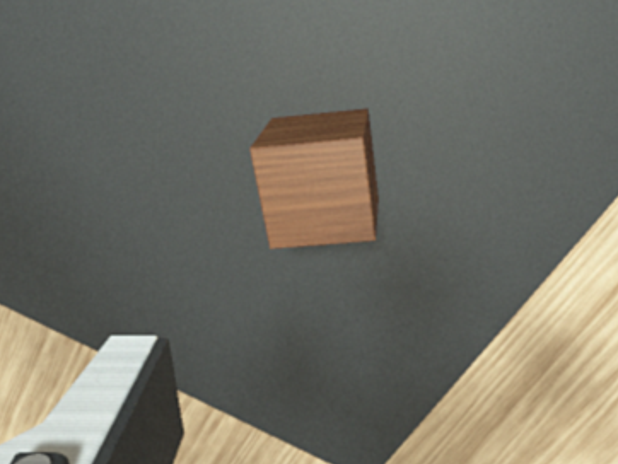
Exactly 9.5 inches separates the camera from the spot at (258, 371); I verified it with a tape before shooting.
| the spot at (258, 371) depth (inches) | 9.5 |
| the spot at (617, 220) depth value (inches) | 7.7 |
